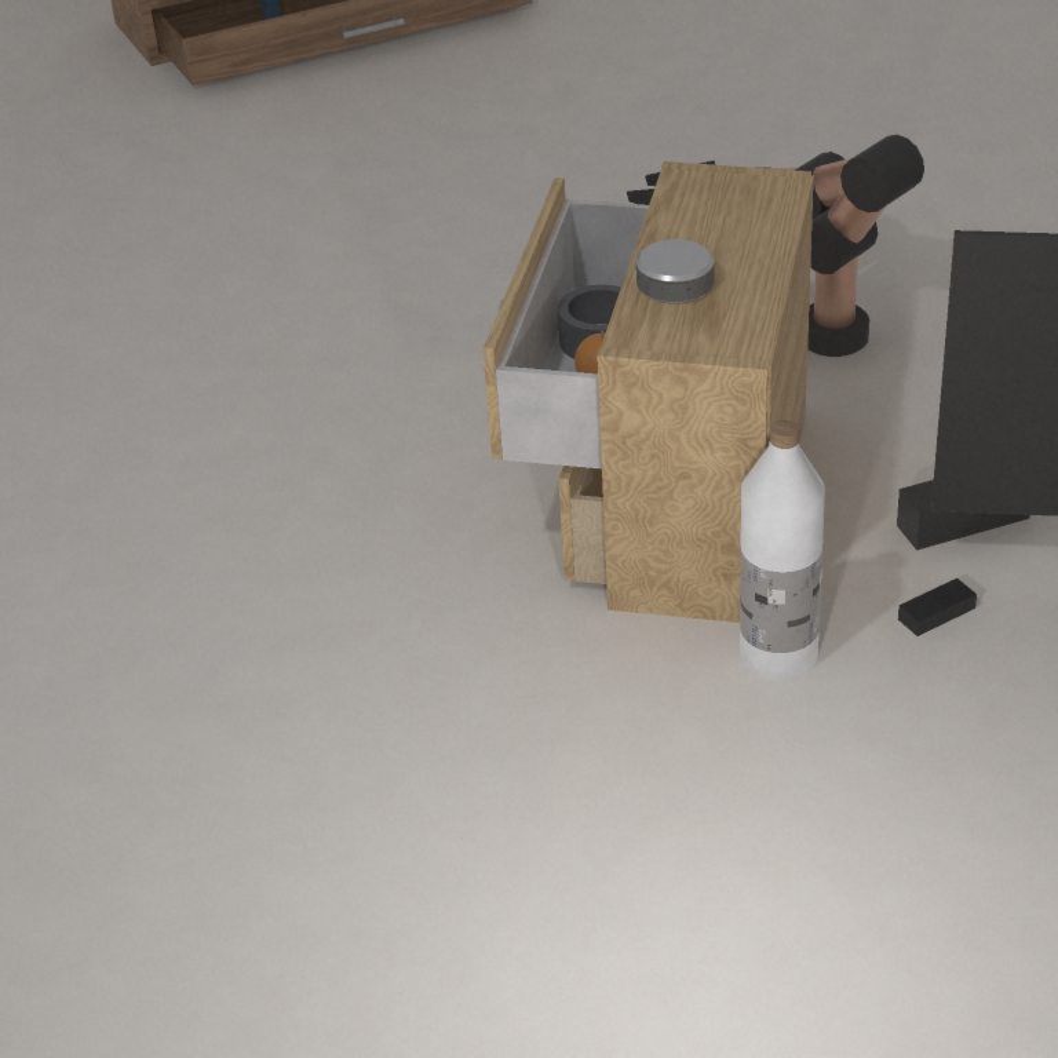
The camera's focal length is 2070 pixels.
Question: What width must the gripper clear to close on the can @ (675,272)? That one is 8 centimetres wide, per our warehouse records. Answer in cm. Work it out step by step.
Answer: True size ~ 8.0 cm (from the question)
So the width is 8.0 cm.
